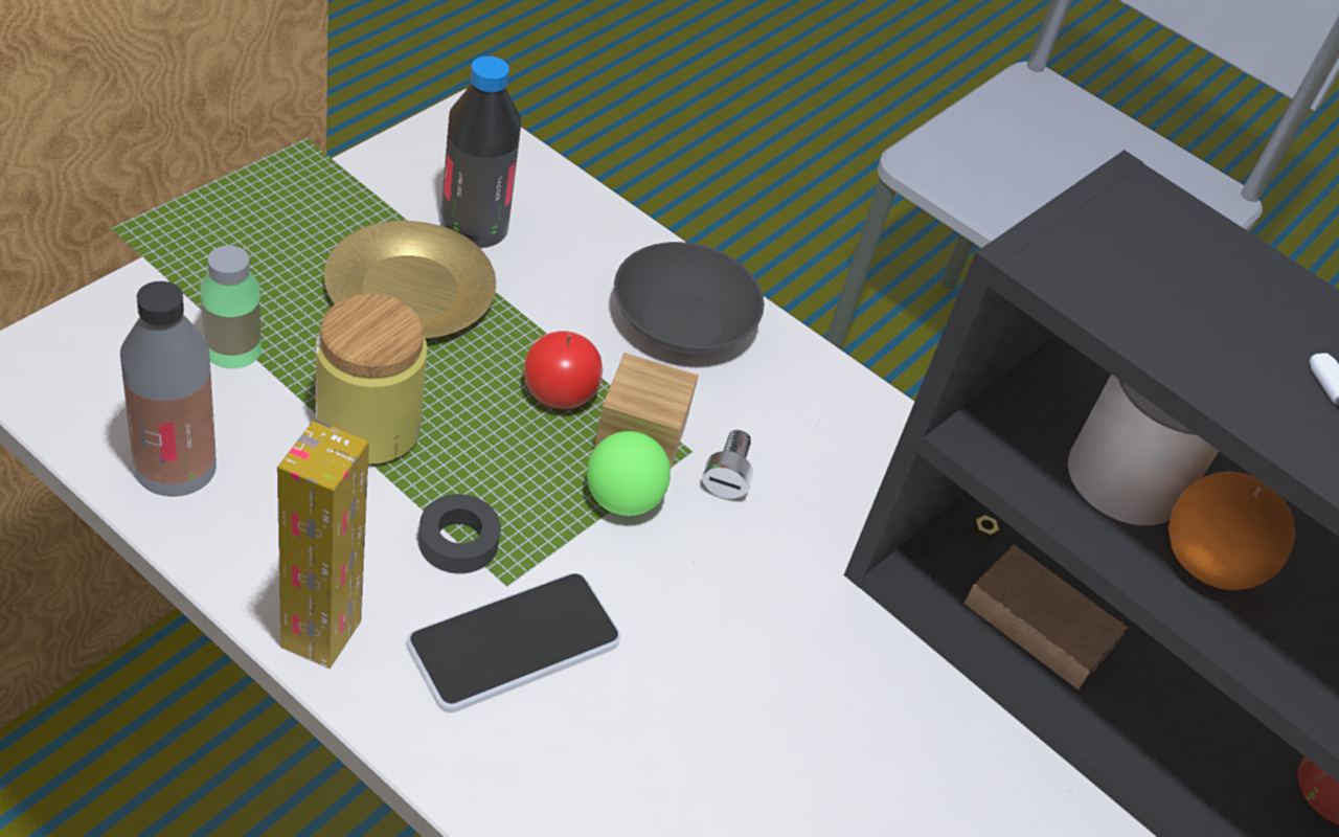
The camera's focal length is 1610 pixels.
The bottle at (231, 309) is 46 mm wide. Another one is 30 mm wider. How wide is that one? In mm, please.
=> 76
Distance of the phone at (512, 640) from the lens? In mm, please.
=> 1200
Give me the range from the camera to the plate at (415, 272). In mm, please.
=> 1450
